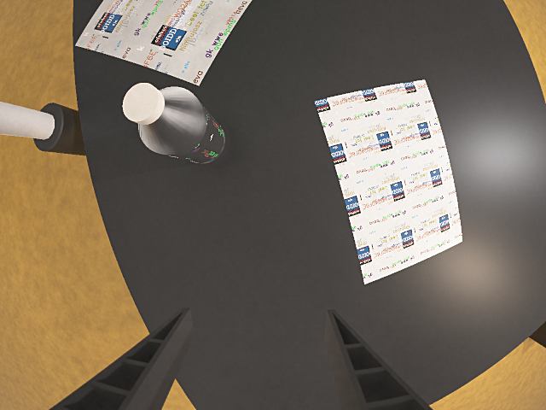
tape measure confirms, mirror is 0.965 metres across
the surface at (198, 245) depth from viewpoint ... 0.386 metres
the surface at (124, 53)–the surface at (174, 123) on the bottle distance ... 0.298 metres
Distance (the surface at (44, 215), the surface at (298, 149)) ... 1.357 metres
